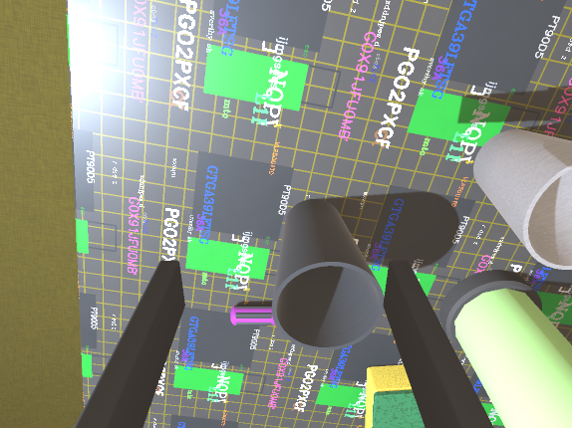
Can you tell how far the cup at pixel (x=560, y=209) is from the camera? 29.9 cm
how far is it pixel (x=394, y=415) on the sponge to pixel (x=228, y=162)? 30.4 cm
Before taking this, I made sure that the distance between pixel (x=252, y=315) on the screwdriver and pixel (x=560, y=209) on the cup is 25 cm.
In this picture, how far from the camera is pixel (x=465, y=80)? 28.3 cm
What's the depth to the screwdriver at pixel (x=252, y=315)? 35.1 cm
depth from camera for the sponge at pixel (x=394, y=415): 38.5 cm
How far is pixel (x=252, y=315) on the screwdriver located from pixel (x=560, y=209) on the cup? 25 cm
